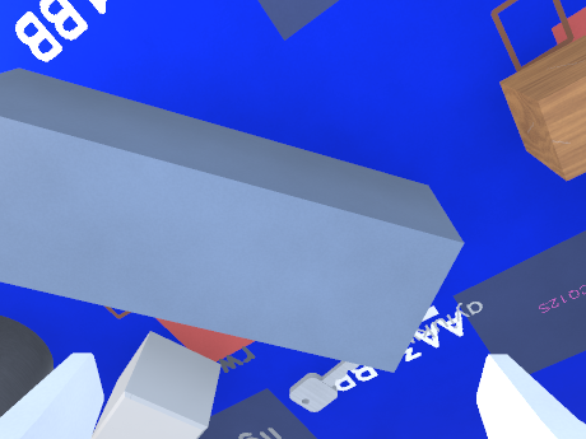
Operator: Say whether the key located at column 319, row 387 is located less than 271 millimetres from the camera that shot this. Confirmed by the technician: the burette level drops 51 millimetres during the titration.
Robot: Yes
